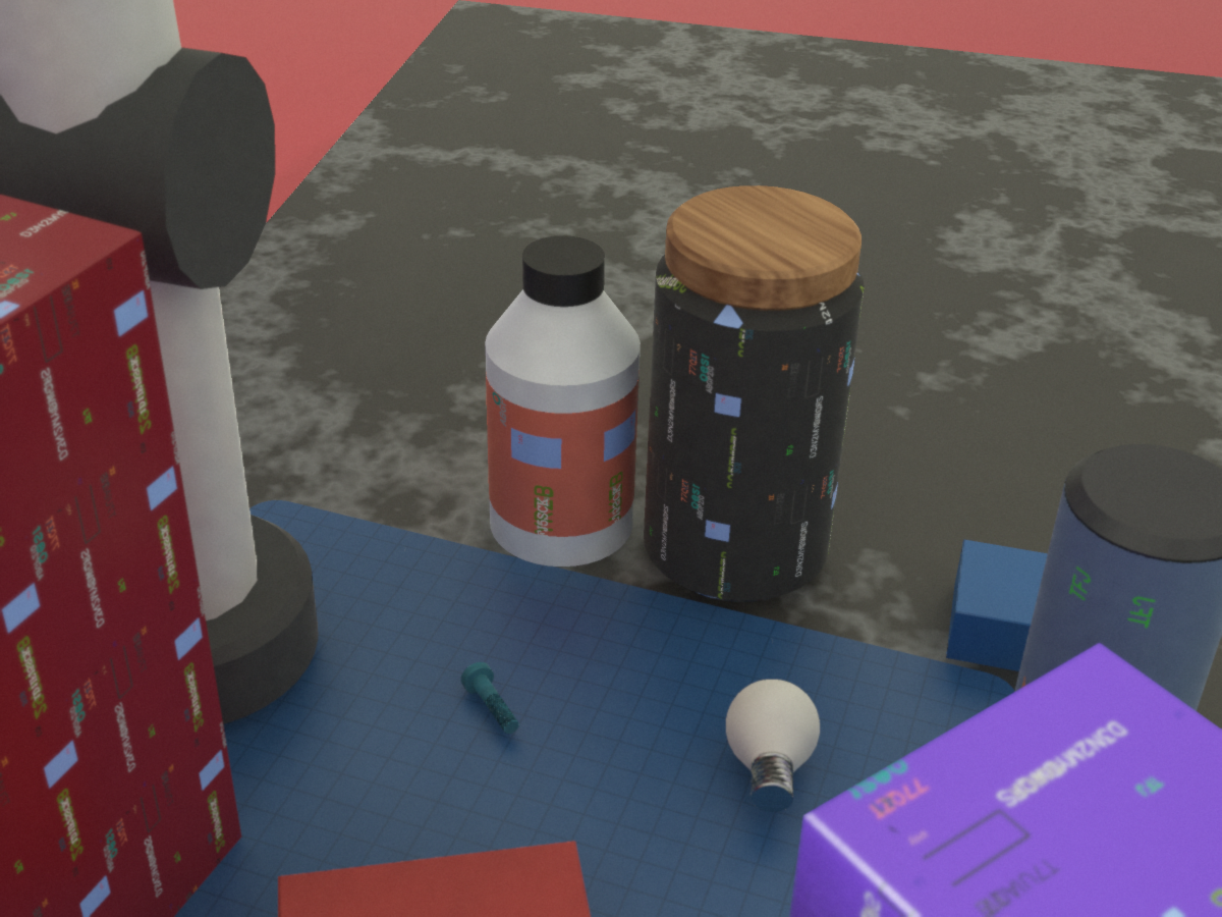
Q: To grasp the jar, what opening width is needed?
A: About 0.071 m
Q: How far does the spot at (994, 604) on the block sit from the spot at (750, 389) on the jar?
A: About 0.123 m
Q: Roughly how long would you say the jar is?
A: About 0.155 m
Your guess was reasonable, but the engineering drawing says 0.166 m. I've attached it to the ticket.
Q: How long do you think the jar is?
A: 0.166 m
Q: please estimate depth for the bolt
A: About 0.594 m
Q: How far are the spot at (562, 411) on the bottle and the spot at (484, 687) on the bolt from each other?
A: About 0.112 m
